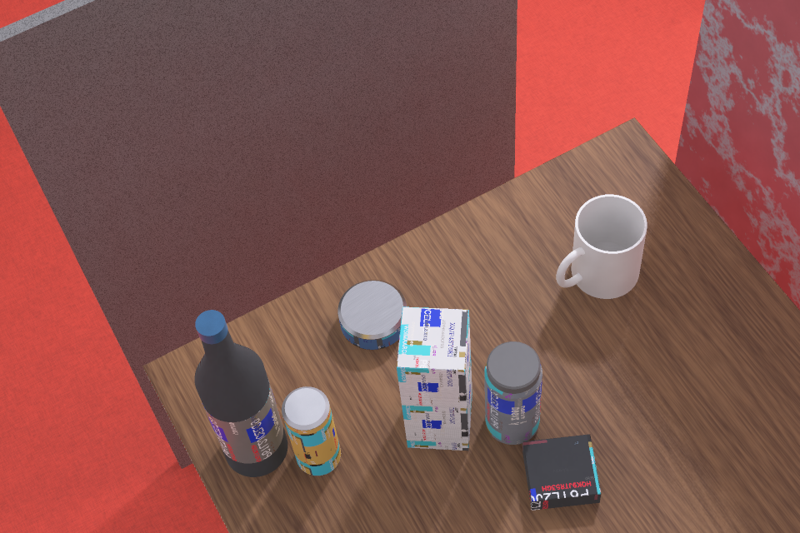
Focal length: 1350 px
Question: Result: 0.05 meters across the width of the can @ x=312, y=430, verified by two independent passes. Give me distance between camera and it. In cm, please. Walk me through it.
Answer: Physical span ≈ 5.0 cm, as given
Endpoints: (289, 436), (334, 425)
Span in the image = √((334 - 289)² + (436 - 425)²) = 46 px
Depth = focal length · physical span / span in the image = 1350 · 5.0 / 46 = 146.7 cm
